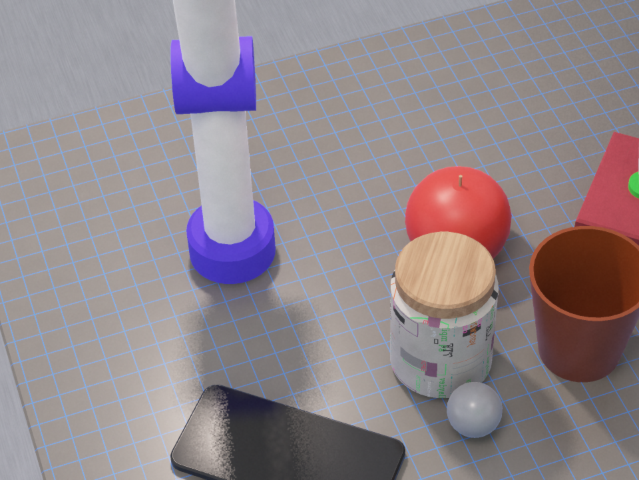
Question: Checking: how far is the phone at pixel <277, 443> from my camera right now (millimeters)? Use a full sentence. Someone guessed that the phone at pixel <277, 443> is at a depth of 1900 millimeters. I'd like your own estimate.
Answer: The camera is separated from the phone at pixel <277, 443> by 1158 millimeters.

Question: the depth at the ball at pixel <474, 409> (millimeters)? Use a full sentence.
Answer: The distance from the camera to the ball at pixel <474, 409> is 1138 millimeters.

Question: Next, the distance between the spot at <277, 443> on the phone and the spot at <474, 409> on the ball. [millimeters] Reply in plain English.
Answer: Straight-line distance, the spot at <277, 443> on the phone to the spot at <474, 409> on the ball: 143 millimeters.

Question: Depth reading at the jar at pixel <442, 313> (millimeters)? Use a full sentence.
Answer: The distance from the camera to the jar at pixel <442, 313> is 1112 millimeters.

